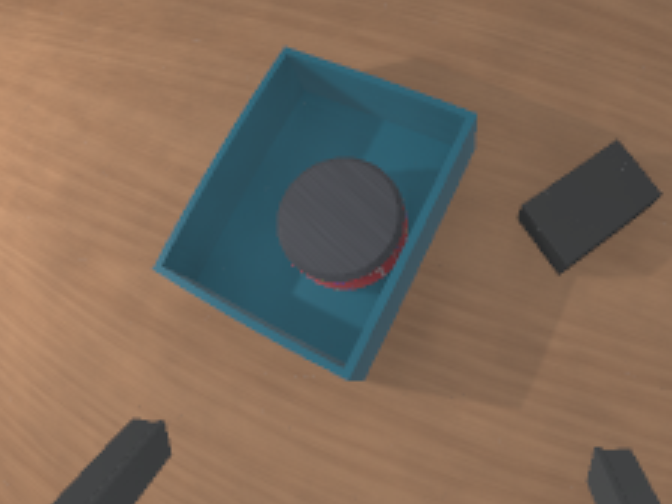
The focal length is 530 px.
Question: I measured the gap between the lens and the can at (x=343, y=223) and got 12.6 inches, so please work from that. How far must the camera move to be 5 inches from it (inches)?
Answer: 7.6 inches.

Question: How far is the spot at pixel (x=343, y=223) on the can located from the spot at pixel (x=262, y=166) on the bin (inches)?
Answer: 3.7 inches.

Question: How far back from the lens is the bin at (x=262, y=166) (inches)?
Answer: 15 inches.

